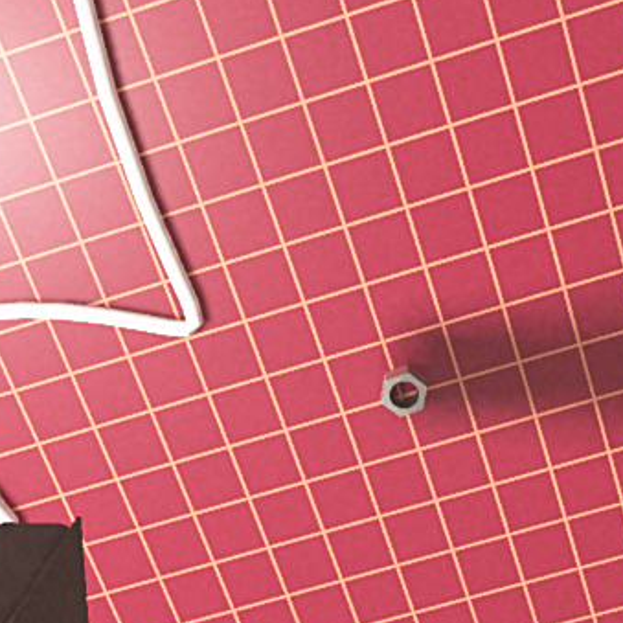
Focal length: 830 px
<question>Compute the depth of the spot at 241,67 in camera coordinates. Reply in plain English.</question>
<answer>The camera is separated from the spot at 241,67 by 175 mm.</answer>
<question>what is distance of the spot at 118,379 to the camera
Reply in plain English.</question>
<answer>The camera is separated from the spot at 118,379 by 201 mm.</answer>
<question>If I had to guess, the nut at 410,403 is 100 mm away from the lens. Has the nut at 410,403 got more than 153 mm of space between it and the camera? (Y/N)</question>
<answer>Y</answer>
